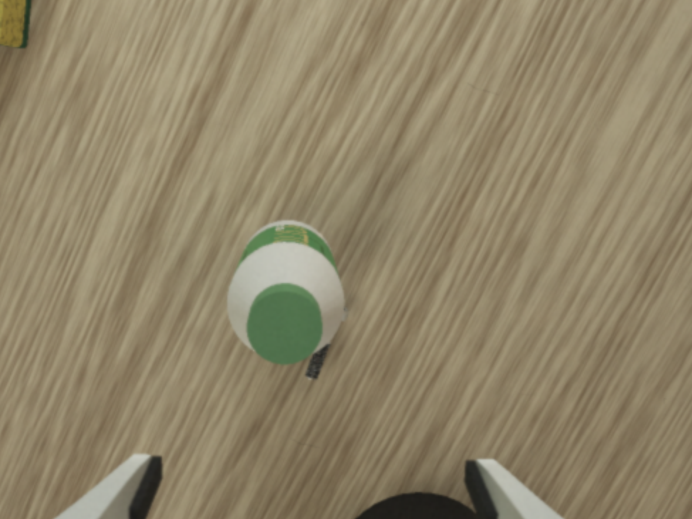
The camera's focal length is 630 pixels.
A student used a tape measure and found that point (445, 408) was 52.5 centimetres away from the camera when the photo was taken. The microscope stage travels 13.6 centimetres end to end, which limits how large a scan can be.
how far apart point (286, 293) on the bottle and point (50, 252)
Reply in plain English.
The direct distance between point (286, 293) on the bottle and point (50, 252) works out to 23.8 centimetres.
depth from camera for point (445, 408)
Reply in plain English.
The distance between the lens and point (445, 408) is 52.5 centimetres.
